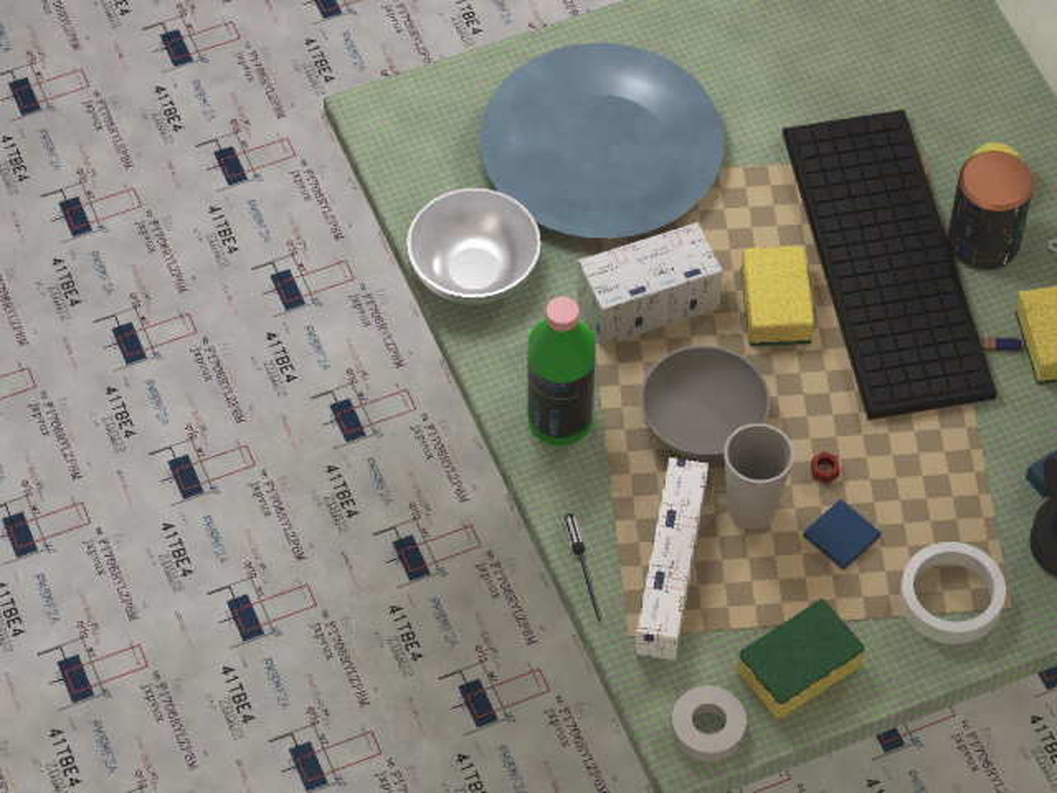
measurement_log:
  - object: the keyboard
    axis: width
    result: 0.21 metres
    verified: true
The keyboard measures 0.21 metres across.
